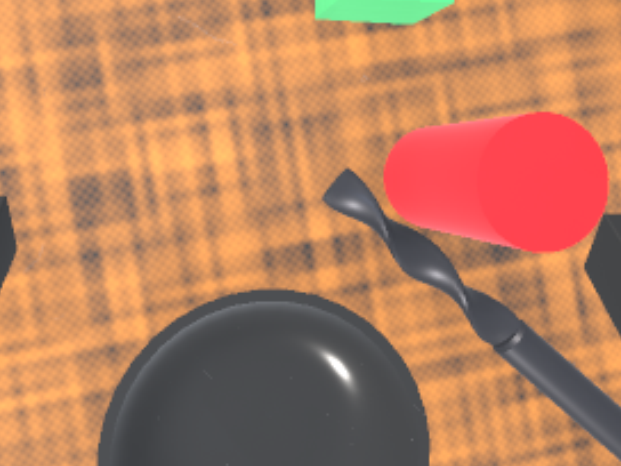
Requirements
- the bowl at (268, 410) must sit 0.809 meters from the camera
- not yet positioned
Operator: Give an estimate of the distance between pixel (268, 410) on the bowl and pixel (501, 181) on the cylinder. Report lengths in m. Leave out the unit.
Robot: 0.092
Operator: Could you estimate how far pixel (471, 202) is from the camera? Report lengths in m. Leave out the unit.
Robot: 0.157
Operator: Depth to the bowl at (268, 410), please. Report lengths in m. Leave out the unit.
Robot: 0.205
